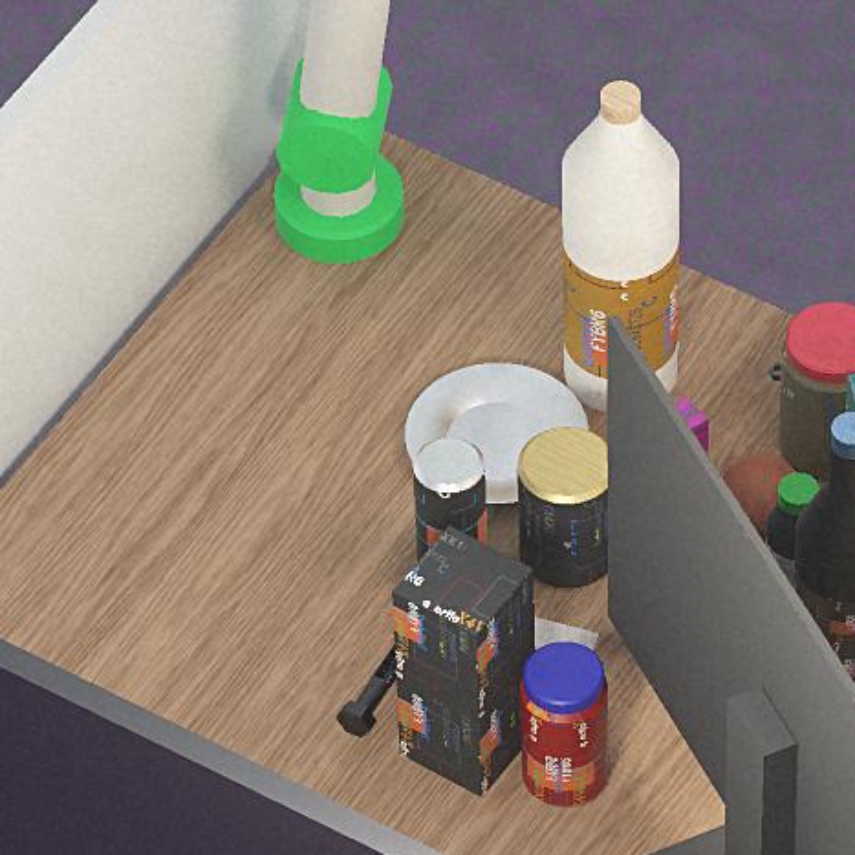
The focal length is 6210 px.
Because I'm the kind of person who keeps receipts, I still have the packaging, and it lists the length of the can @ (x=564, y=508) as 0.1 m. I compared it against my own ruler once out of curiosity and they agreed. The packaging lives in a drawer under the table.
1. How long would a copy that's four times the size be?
It works out to 0.4 m.
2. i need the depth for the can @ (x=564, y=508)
It's 3.68 m away.
